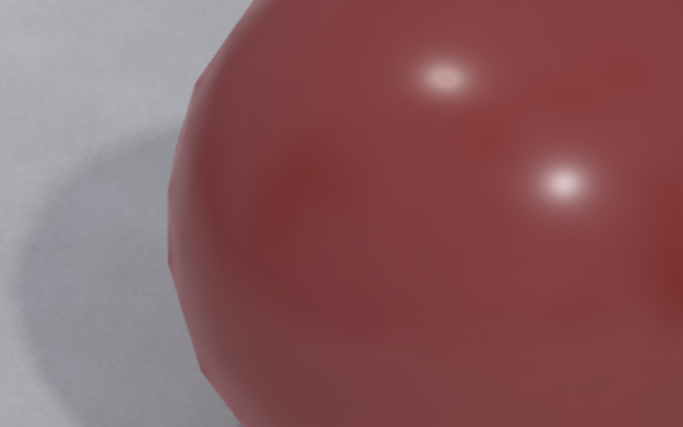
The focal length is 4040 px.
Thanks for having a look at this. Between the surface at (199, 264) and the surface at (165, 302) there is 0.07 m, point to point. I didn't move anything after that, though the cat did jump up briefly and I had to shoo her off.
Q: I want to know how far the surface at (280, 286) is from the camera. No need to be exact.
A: 0.48 m.
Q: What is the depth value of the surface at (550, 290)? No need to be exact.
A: That's 0.47 m.
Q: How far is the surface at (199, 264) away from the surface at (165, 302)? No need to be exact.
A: You said it's 0.07 m.
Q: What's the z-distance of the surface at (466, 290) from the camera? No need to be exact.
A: The camera is 0.47 m from the surface at (466, 290).
